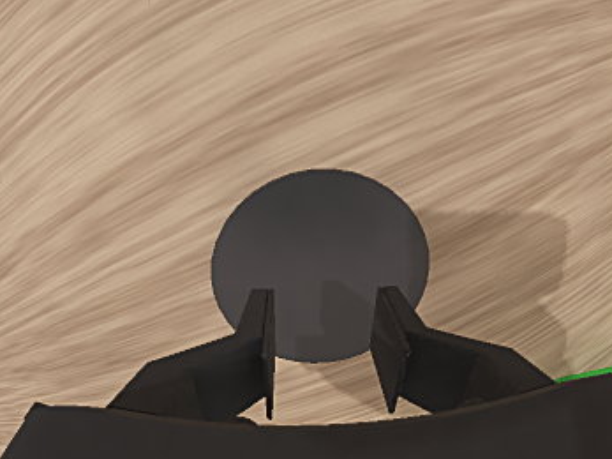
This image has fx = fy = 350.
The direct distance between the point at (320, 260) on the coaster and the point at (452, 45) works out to 100 mm.
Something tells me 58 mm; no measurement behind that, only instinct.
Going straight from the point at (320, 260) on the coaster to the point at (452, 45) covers 100 mm.
